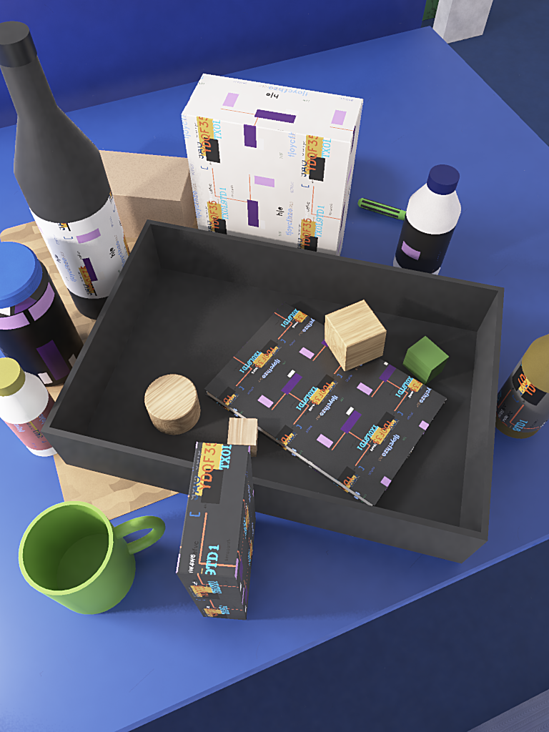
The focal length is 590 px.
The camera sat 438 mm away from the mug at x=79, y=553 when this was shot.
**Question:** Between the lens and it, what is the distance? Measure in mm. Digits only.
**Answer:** 438

